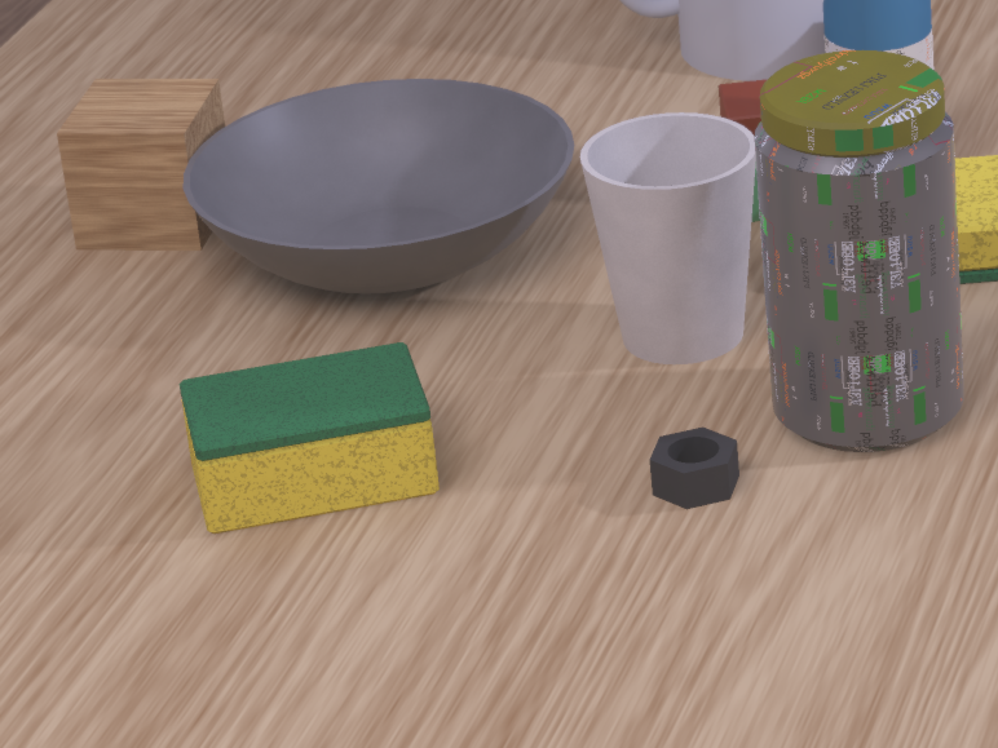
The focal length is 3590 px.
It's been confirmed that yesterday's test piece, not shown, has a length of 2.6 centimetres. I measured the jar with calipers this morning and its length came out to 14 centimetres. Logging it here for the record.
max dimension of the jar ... 14 centimetres
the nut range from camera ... 123 centimetres
